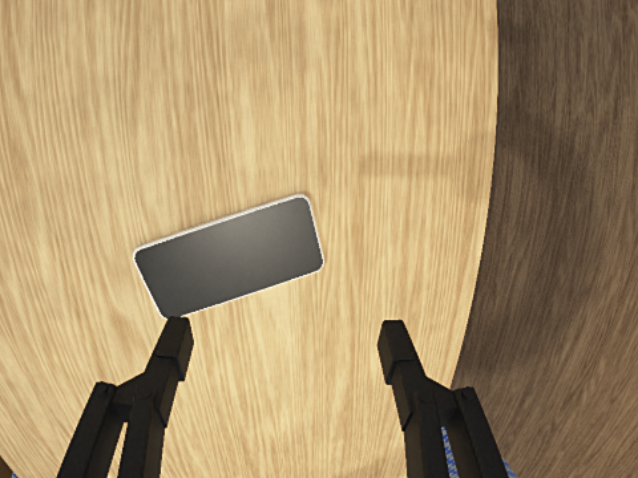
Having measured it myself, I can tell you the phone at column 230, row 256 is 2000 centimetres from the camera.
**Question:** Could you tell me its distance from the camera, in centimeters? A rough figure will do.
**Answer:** I think there's been a mix-up: it looks like 31 centimetres, not 2000 centimetres.

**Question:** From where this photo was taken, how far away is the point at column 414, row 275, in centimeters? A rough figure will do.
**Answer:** ~39 centimetres

